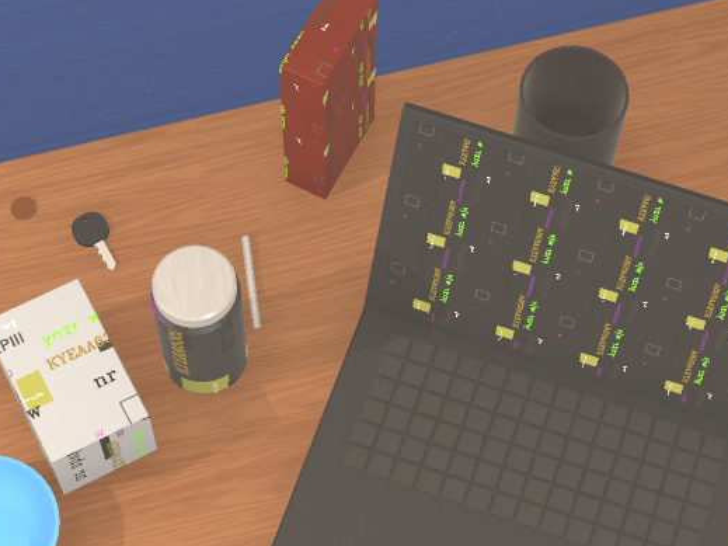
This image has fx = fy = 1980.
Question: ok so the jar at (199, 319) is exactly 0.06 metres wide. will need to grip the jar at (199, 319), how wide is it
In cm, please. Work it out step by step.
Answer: True size ≈ 6.0 cm (given)
So the width is 6.0 cm.
